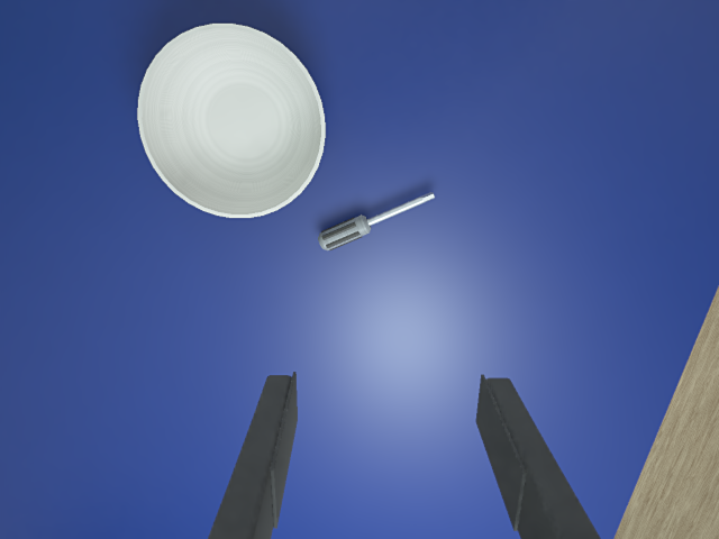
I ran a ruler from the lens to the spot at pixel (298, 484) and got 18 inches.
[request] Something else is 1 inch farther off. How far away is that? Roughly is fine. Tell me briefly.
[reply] It works out to 19 inches.
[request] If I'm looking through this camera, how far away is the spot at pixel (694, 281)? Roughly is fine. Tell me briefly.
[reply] Along the camera's viewing axis, the spot at pixel (694, 281) is 15 inches out.
